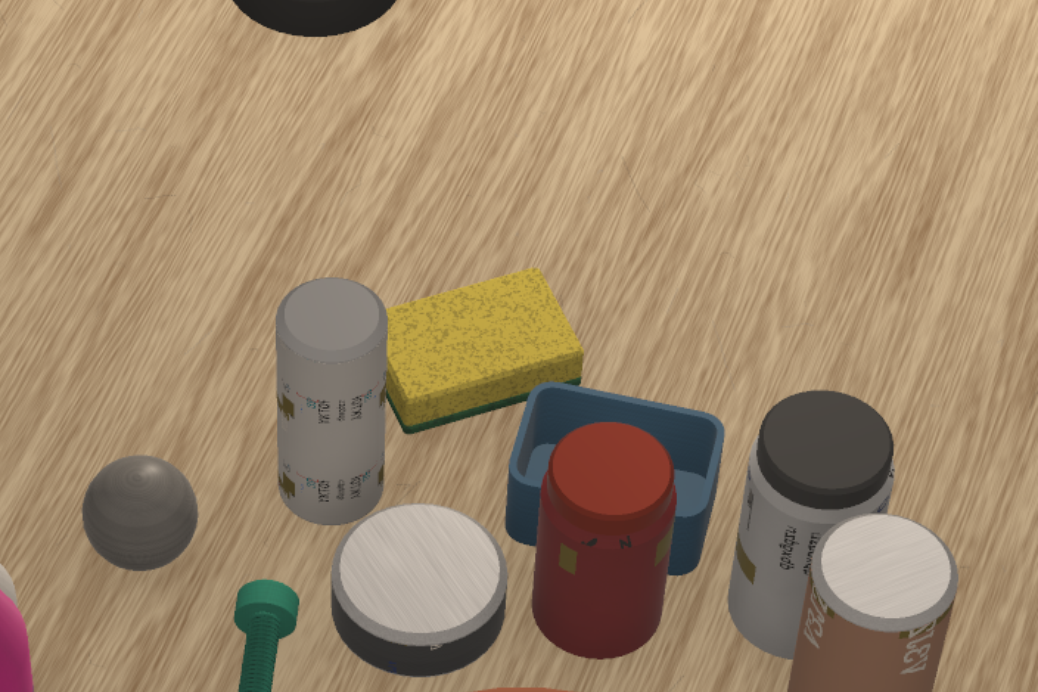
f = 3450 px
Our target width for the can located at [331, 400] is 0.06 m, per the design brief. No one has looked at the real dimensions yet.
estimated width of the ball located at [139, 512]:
0.05 m
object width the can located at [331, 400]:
0.05 m
